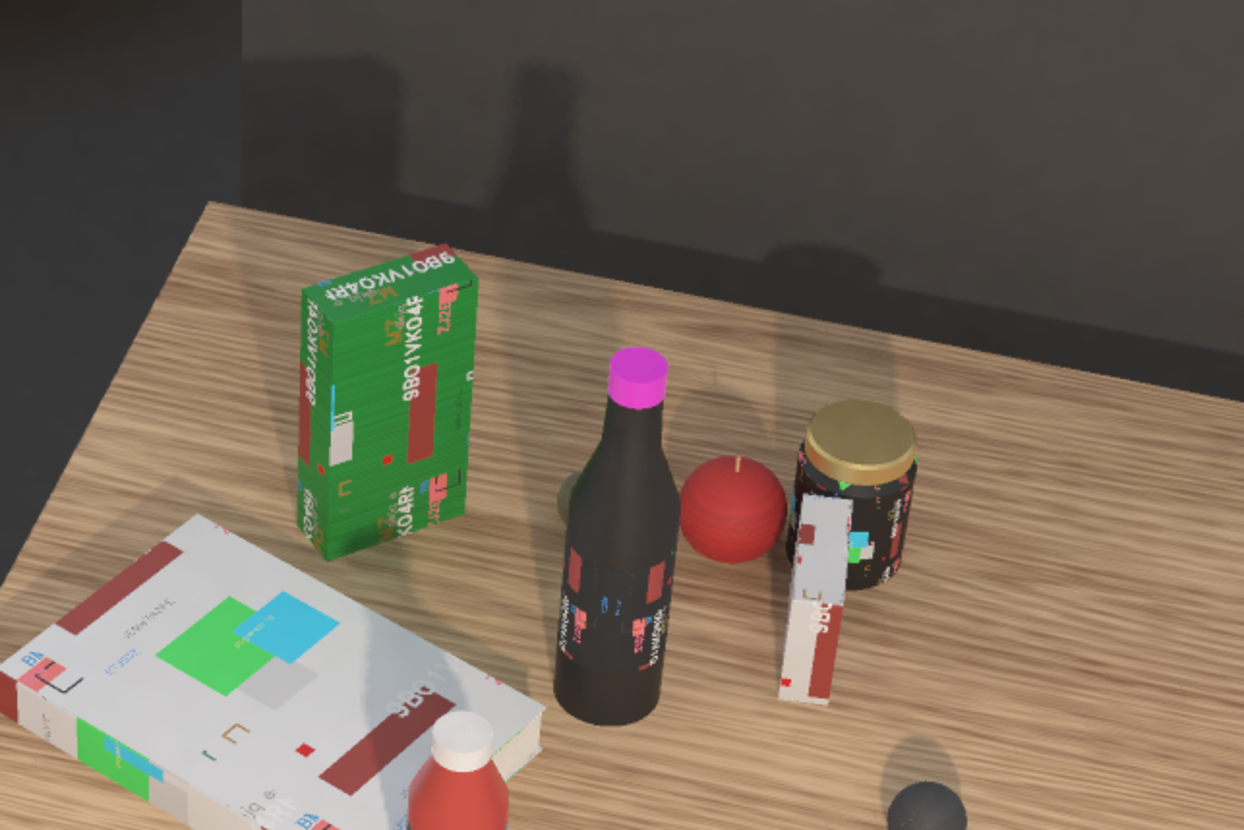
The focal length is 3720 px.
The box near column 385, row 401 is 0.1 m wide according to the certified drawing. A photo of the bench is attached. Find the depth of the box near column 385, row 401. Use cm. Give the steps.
Real size = 10.0 cm (your figure)
Edges: (301, 400), (471, 404)
Apparent size = sqrt((471 - 301)^2 + (404 - 400)^2) = 170 px
Distance from the camera = focal length * real size / apparent size = 3720 * 10.0 / 170 = 218.8 cm
